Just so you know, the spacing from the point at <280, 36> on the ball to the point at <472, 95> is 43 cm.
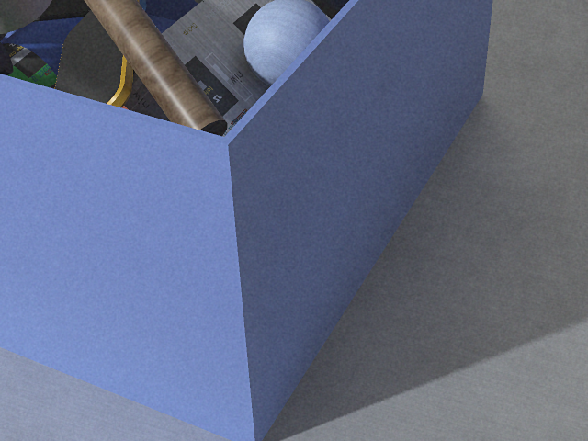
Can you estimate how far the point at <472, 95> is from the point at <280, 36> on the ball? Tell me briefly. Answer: 43 cm, as you mentioned.
